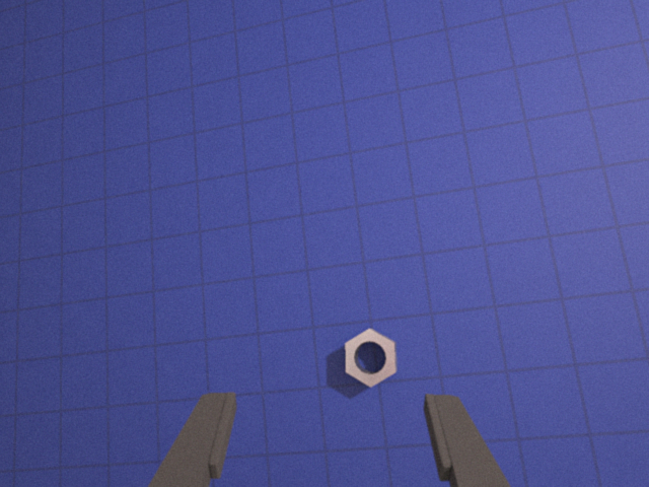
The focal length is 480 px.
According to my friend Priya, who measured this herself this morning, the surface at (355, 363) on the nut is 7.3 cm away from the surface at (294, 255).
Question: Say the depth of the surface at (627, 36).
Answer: 26.3 cm

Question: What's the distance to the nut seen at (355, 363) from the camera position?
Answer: 25 cm

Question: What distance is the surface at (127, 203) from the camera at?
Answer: 31.3 cm

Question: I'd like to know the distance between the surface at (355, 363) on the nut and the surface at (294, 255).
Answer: 7.3 cm

